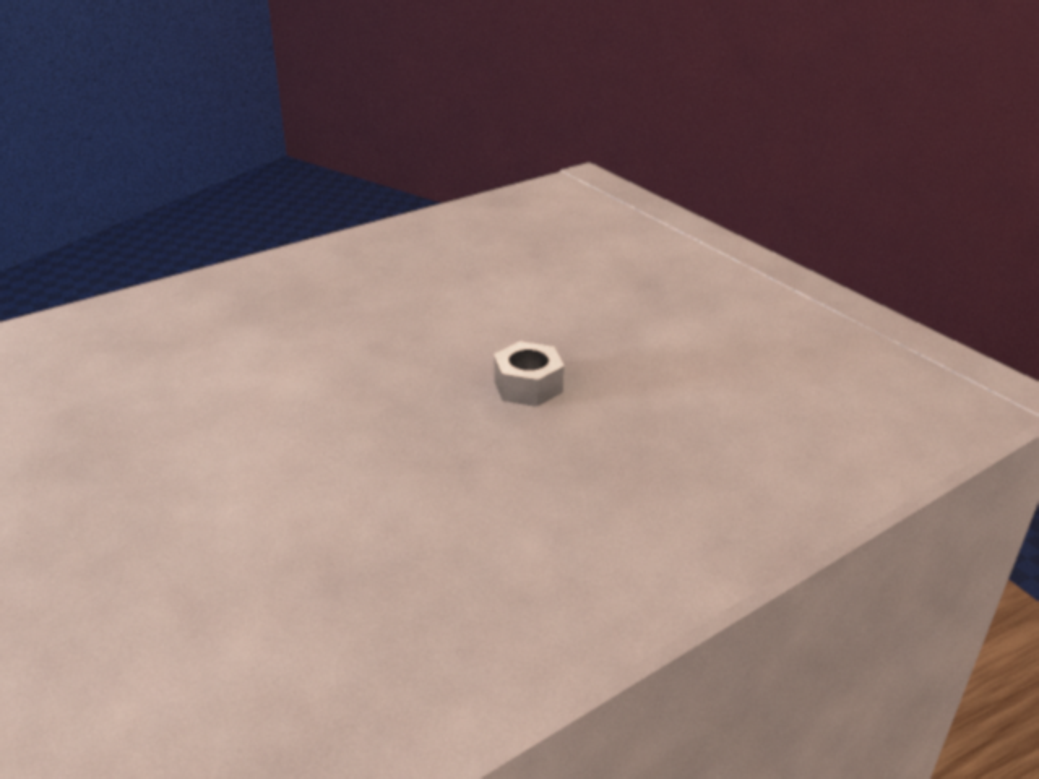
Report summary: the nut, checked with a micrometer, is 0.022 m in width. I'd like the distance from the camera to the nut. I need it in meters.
0.323
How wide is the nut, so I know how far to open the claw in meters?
0.022
